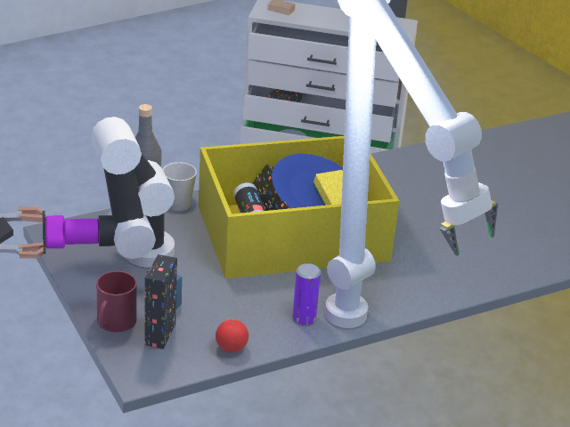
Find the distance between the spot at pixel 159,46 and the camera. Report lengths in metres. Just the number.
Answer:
5.7
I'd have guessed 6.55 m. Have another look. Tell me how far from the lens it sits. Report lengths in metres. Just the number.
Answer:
5.7
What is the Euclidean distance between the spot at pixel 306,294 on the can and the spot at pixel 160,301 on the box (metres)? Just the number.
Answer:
0.32
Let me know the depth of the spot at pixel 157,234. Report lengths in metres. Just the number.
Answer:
2.92
